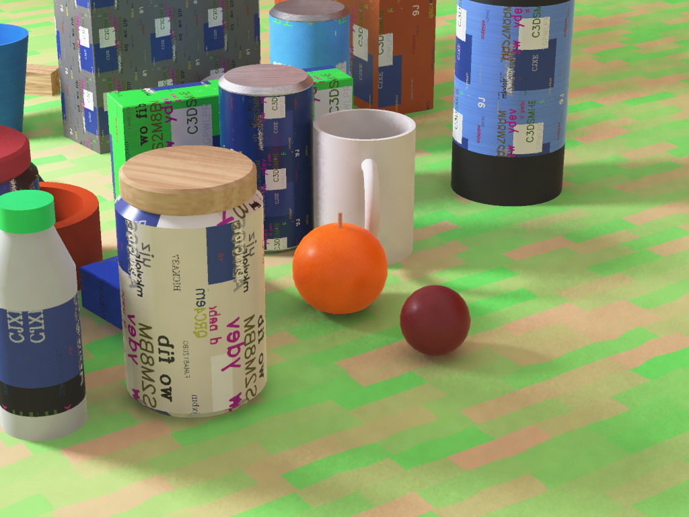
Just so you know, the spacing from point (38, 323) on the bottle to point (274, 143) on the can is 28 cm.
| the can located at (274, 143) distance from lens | 98.9 cm |
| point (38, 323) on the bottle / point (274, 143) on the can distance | 28 cm |
